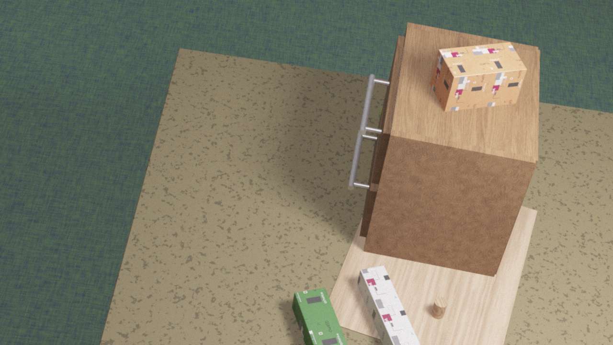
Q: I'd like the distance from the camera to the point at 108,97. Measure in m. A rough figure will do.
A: The z-distance from the camera to the point at 108,97 is 3.3 meters.
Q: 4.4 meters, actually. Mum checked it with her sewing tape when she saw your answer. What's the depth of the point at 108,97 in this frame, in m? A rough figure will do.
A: Seen from the camera, the point at 108,97 lies at a depth of 4.4 meters.
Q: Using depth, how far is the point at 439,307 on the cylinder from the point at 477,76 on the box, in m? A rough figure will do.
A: The straight-line distance between the point at 439,307 on the cylinder and the point at 477,76 on the box is 0.5 meters.
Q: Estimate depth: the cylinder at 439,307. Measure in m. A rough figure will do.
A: The cylinder at 439,307 is at a depth of 2.5 meters.
